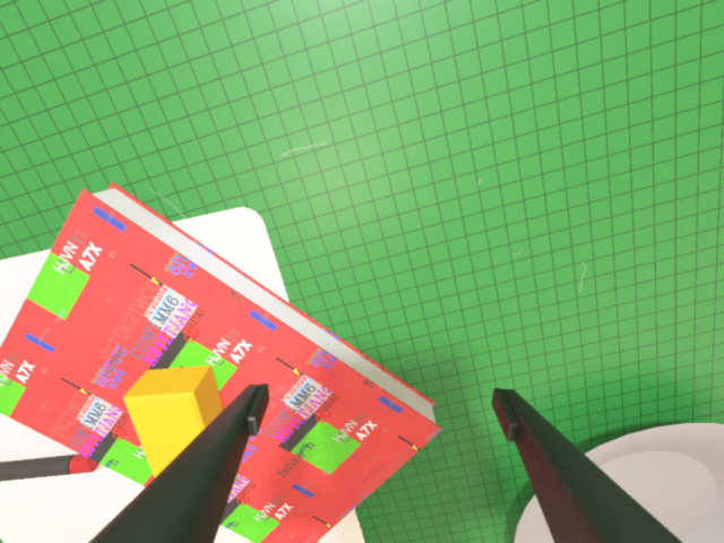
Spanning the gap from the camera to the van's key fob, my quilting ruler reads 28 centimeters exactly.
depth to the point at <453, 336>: 19 centimeters
